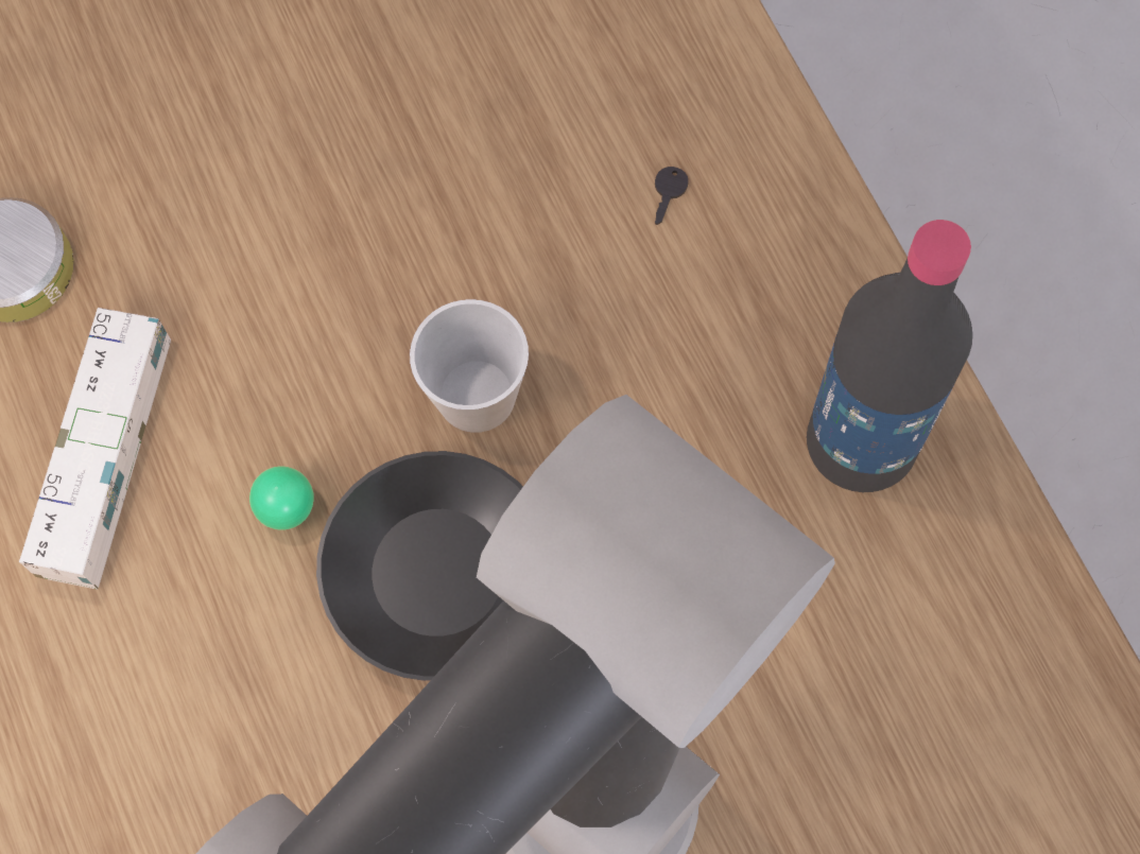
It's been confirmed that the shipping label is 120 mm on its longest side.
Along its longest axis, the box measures 190 mm.
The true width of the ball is 42 mm.
